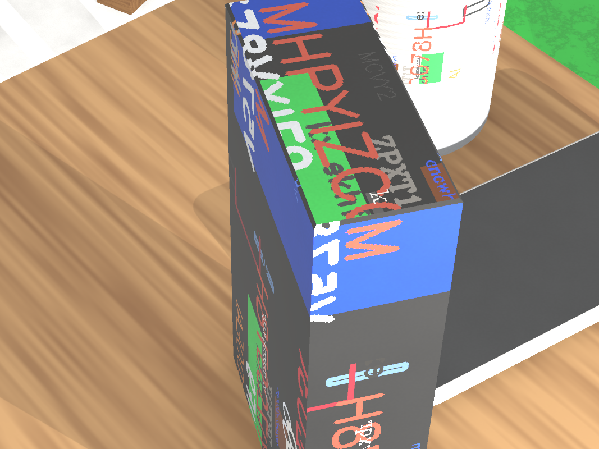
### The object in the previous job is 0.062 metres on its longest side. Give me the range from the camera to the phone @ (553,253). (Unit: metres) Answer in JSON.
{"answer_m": 0.506}

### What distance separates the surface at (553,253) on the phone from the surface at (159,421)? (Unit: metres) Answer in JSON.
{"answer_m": 0.156}

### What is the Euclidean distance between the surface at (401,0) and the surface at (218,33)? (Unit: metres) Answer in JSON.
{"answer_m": 0.131}

